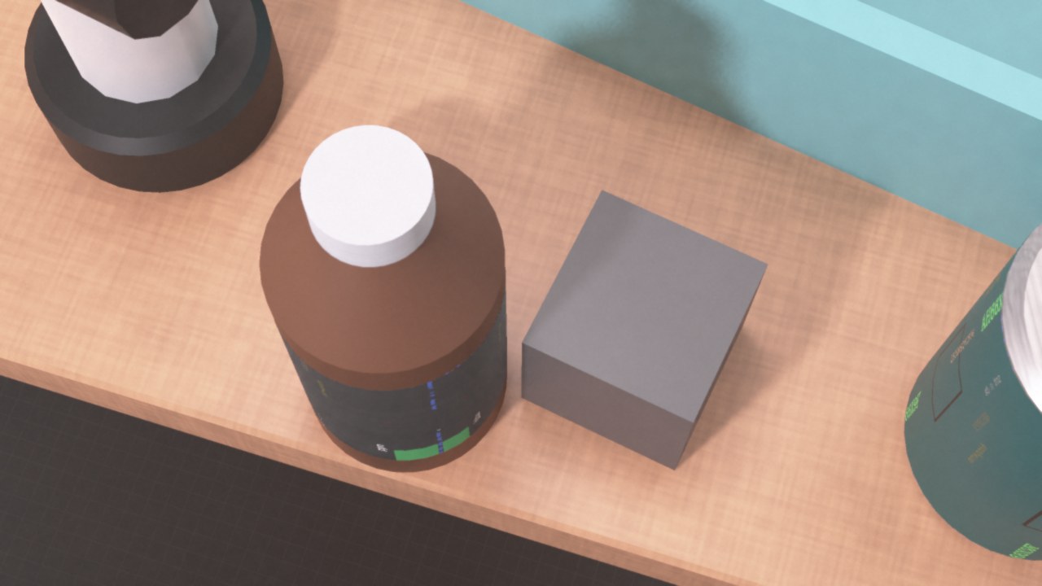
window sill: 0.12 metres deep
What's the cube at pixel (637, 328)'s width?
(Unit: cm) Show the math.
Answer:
Distance from the camera ≈ 42.8 cm
Opposite edges: (551, 287), (722, 367)
Size in the image = √((722 − 551)² + (367 − 287)²) = 189 px
Focal length ≈ 1530 px
True size = distance from the camera × size in the image ÷ focal length = 42.8 × 189 ÷ 1530 = 5.3 cm
